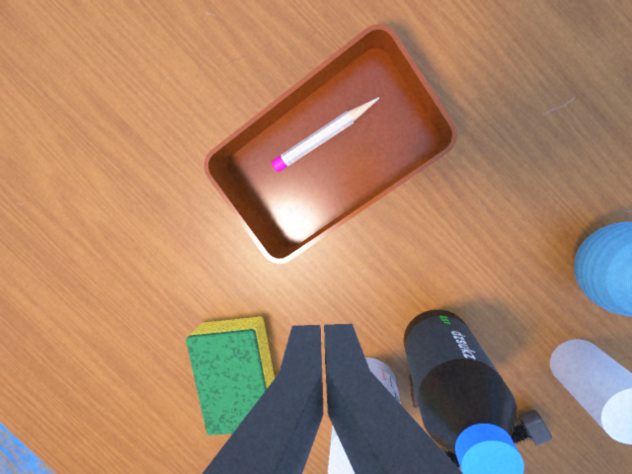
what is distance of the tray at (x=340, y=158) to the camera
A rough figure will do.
31 centimetres.
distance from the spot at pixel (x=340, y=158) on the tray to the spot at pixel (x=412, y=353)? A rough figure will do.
16 centimetres.
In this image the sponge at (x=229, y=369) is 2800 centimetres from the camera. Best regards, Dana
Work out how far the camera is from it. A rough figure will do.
That 2800 centimetres doesn't fit this picture. I'd estimate 32 centimetres.
